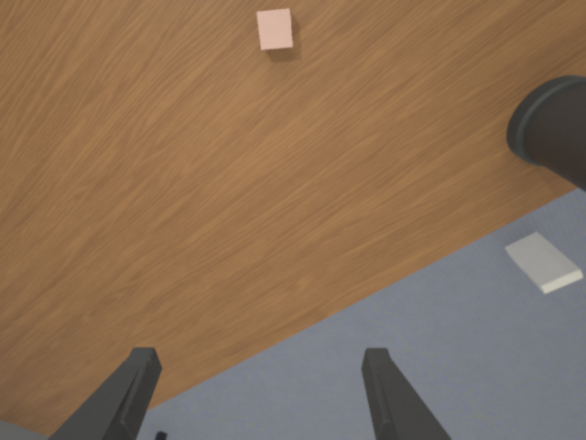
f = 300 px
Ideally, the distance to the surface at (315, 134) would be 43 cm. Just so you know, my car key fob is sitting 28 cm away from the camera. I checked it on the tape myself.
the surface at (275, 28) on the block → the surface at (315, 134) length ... 11 cm
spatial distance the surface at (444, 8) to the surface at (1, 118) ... 46 cm
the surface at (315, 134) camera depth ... 33 cm
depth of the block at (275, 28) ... 26 cm
